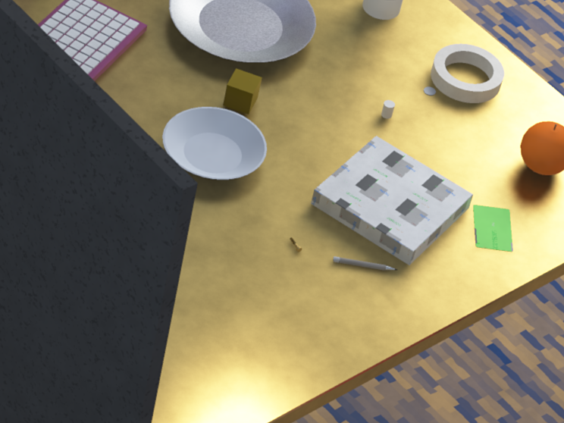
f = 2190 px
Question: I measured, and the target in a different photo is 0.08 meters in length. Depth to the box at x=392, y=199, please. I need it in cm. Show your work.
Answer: Physical span ~ 17.5 cm
Endpoints: (340, 167), (443, 231)
Span in the image = sqrt((443 - 340)**2 + (231 - 167)**2) = 121 px
Depth = focal length * physical span / span in the image = 2190 * 17.5 / 121 = 316.7 cm
